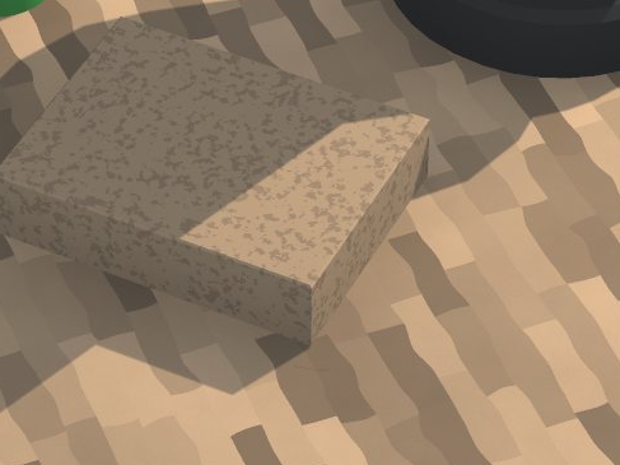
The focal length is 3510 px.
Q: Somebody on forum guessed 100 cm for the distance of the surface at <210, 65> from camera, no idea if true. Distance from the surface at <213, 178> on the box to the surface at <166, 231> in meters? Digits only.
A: 0.03
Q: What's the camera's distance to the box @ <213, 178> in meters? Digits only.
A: 1.29
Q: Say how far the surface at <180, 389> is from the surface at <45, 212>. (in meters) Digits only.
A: 0.09
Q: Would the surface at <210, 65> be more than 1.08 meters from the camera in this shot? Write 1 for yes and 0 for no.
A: 1
